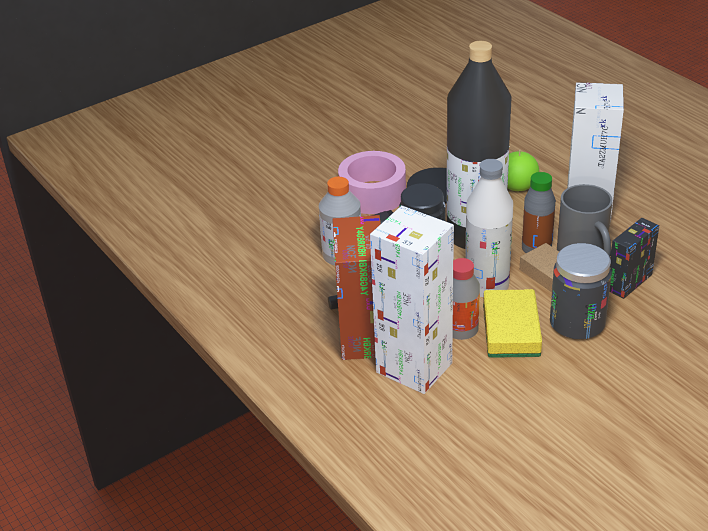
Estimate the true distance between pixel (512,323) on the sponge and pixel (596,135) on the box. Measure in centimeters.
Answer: roughly 31 cm
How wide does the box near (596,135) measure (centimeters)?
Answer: roughly 7 cm
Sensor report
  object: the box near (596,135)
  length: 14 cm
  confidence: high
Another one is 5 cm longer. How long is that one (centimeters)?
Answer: 19 cm
